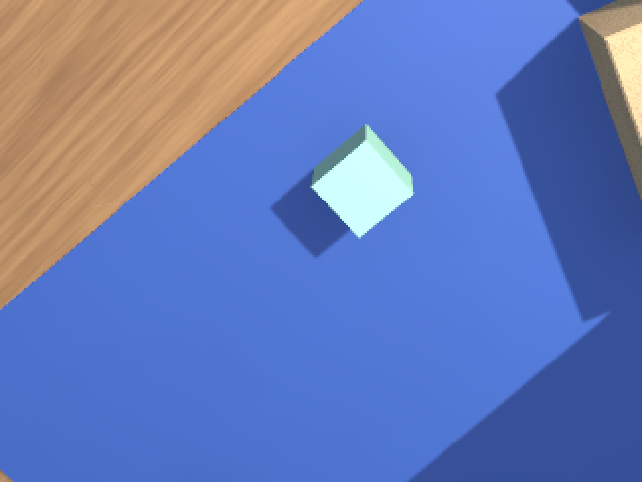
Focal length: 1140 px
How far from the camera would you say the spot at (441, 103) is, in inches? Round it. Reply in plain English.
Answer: Roughly 17in.
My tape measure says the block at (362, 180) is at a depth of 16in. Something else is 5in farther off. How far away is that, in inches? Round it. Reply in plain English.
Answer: It works out to 21in.
